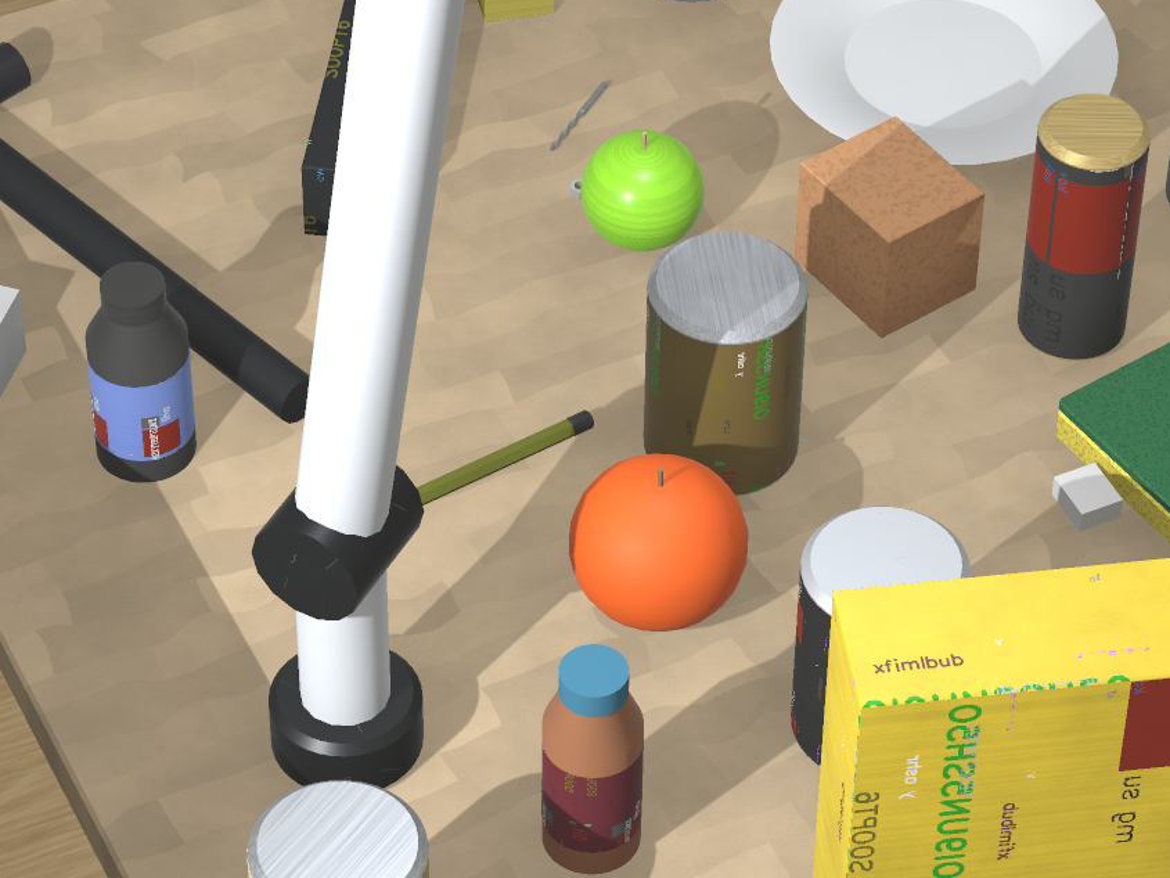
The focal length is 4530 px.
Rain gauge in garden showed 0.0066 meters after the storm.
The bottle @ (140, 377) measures 0.05 meters across.
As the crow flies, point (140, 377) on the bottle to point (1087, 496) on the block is 0.45 meters.
